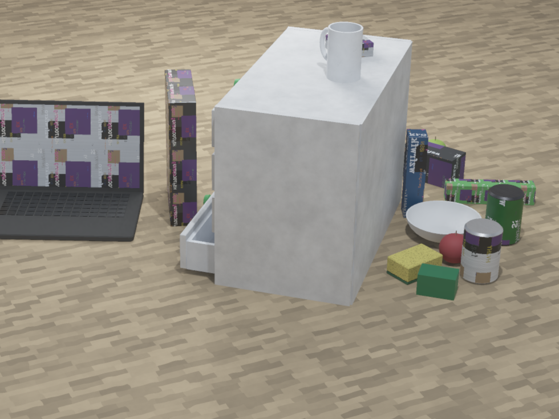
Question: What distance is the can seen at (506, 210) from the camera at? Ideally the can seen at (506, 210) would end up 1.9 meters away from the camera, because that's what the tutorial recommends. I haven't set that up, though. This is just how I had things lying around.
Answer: Around 2.52 meters.

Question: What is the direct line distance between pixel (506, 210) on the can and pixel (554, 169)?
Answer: Around 0.45 meters.

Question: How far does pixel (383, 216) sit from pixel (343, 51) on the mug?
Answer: Around 0.39 meters.

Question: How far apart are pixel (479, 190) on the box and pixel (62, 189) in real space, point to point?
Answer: Around 0.91 meters.

